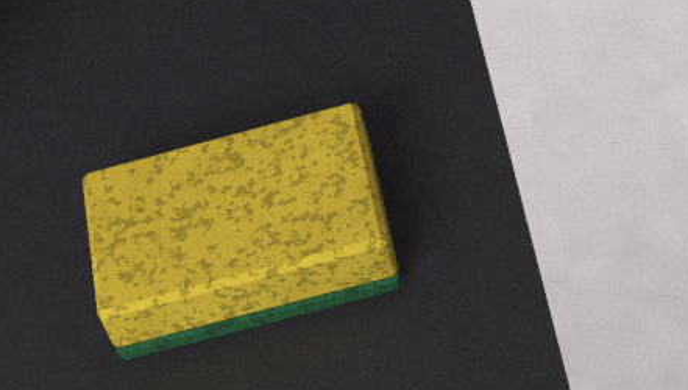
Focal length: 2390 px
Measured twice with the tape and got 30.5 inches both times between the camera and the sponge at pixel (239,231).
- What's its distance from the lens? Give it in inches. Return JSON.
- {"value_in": 30.5}
